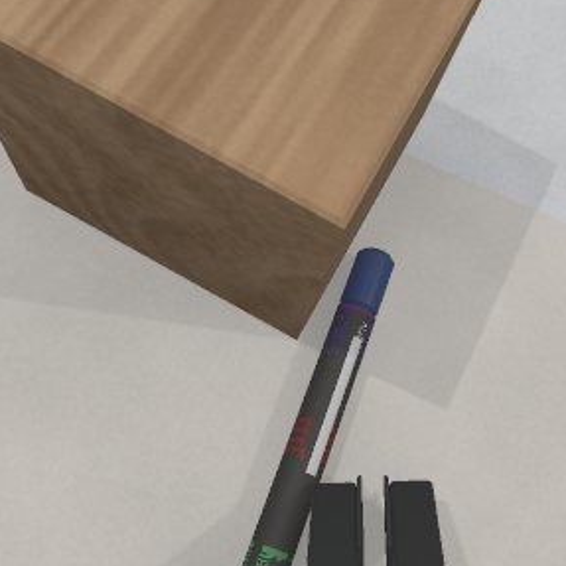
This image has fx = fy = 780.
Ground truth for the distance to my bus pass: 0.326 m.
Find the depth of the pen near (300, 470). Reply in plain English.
The camera depth at the pen near (300, 470) is 0.129 m.
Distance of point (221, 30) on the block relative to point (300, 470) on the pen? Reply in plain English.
In the real scene, point (300, 470) on the pen and point (221, 30) on the block are separated by 0.071 m, point to point.
